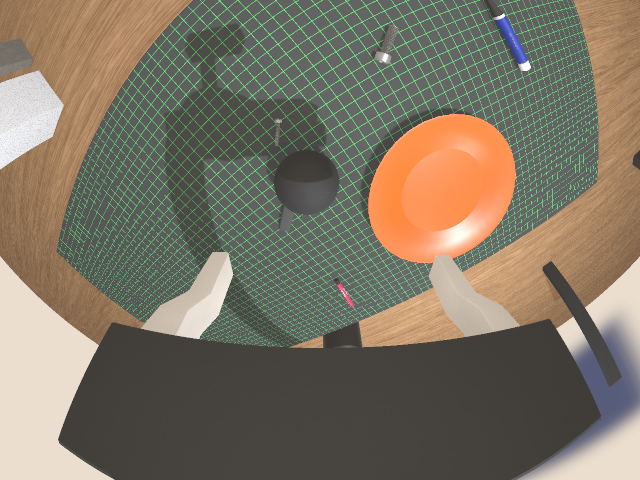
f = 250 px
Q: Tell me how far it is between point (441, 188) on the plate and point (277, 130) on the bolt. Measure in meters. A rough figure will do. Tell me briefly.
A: That's roughly 0.21 metres.
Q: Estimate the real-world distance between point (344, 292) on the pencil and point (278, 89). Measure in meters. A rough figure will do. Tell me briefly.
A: I'd say 0.31 metres.
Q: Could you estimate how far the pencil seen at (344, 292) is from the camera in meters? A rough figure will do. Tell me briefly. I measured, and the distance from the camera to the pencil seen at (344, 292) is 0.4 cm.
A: That 0.4 cm doesn't fit this picture. I'd estimate 0.4 metres.
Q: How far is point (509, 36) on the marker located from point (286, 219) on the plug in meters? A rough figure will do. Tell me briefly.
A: Around 0.35 metres, point to point.
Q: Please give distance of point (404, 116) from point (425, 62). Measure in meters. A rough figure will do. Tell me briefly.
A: roughly 0.07 metres
